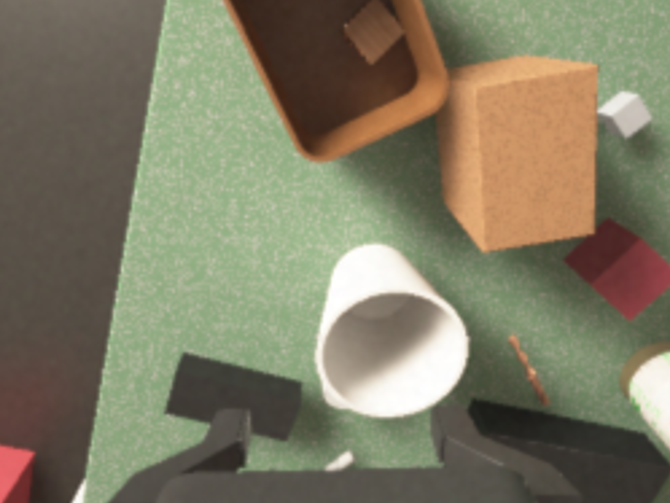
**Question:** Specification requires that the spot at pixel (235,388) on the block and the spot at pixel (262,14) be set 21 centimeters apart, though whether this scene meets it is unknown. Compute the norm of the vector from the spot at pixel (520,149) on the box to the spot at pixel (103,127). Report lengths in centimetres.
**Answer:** 113.4cm

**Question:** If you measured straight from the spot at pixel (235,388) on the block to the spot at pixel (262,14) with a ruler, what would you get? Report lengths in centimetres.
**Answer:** 25.4cm

